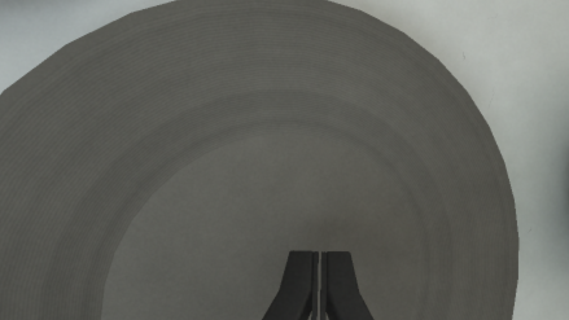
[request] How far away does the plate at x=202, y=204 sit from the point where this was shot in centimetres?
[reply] Roughly 14.6 cm.
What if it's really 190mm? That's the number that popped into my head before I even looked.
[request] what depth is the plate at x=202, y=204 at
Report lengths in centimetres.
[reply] Roughly 14.6 cm.
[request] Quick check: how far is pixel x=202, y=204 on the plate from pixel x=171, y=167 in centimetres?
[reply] Roughly 1.7 cm.
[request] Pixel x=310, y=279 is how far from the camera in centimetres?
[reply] Roughly 12.7 cm.
